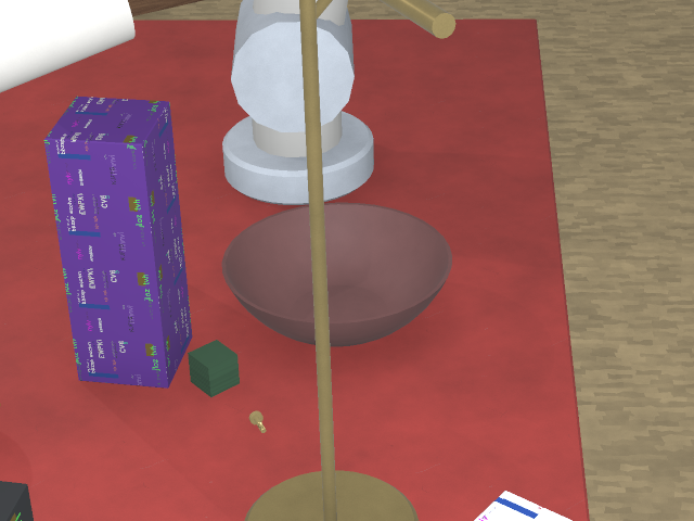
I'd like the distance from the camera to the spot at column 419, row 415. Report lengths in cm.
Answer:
115
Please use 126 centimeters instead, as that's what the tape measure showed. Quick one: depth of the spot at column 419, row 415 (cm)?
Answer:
126
